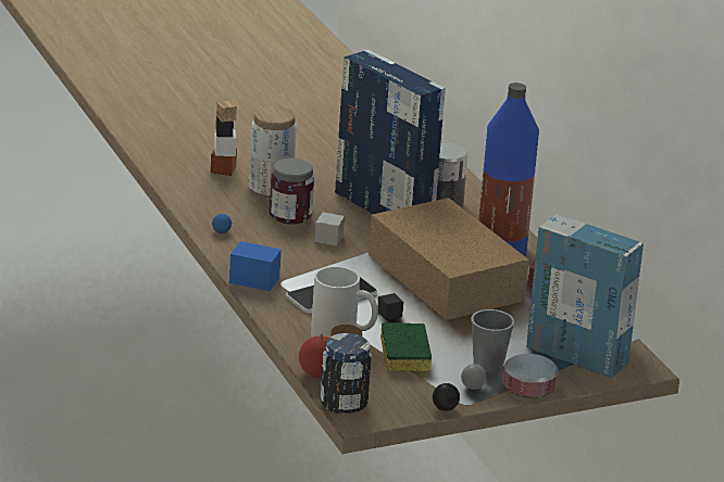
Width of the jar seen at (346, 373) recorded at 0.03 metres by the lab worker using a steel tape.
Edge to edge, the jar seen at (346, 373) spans 0.03 metres.
